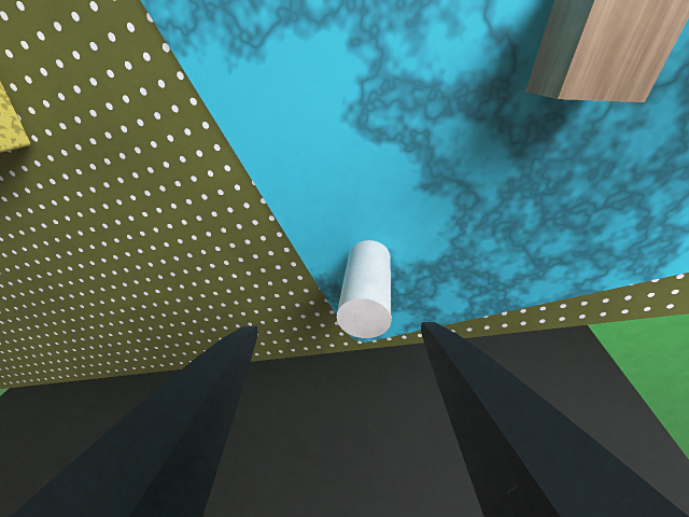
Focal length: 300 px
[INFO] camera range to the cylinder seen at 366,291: 153 mm
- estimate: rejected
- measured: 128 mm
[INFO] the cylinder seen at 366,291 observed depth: 128 mm
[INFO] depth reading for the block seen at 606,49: 88 mm
